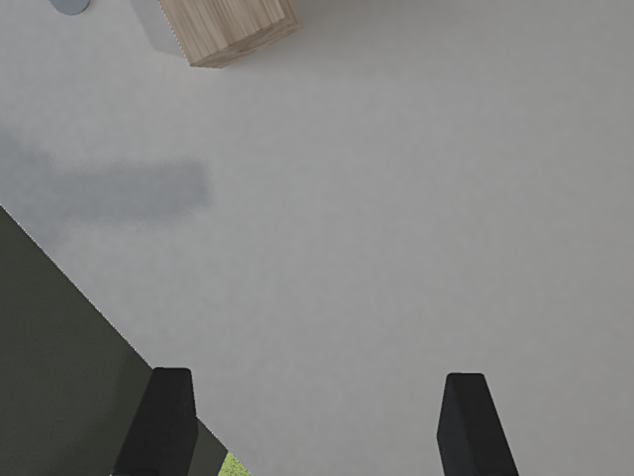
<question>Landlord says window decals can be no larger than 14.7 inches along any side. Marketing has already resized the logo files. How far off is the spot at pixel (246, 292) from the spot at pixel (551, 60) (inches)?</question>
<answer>About 8.2 inches, straight-line.</answer>
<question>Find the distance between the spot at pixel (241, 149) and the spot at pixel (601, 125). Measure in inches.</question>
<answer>~7.5 inches</answer>
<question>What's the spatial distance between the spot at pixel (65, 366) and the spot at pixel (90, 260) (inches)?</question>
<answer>Close to 18.4 inches.</answer>
